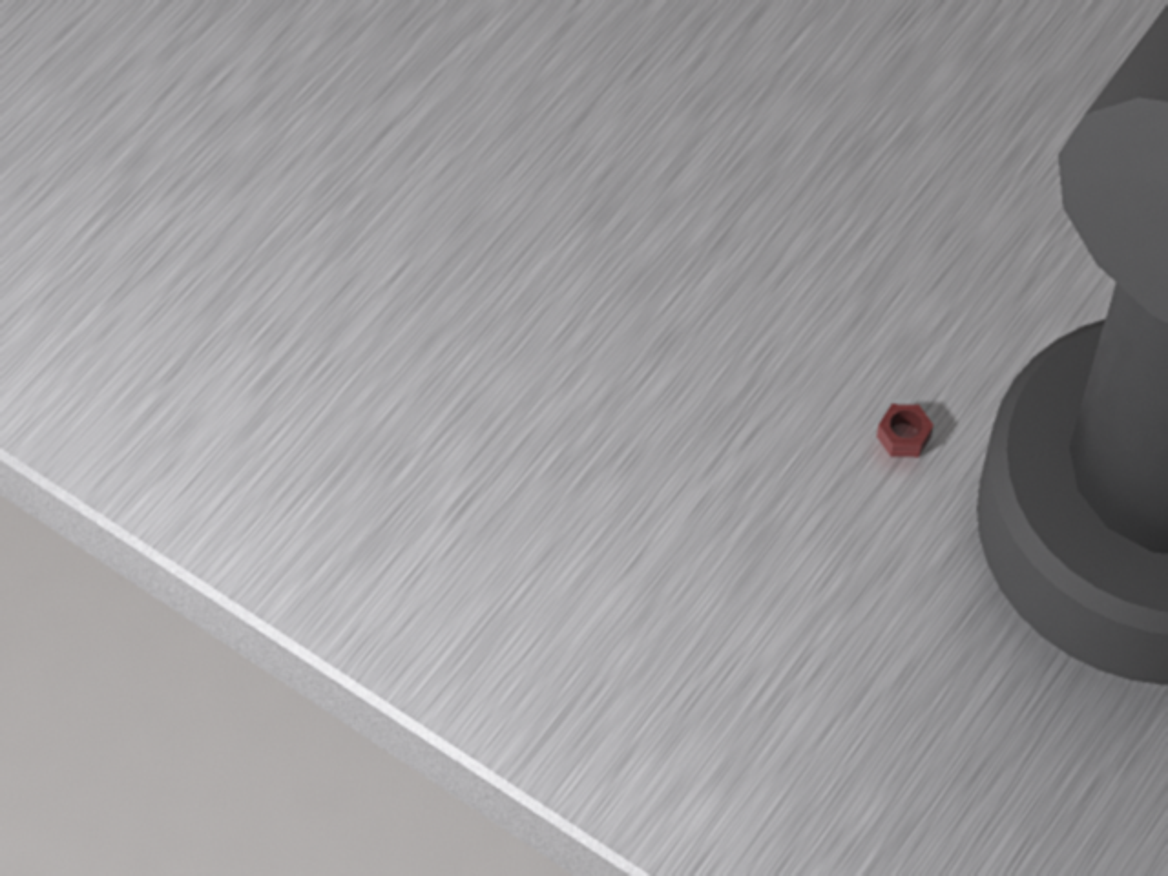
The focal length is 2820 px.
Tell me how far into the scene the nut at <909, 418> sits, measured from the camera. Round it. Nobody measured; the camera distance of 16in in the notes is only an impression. 30in.
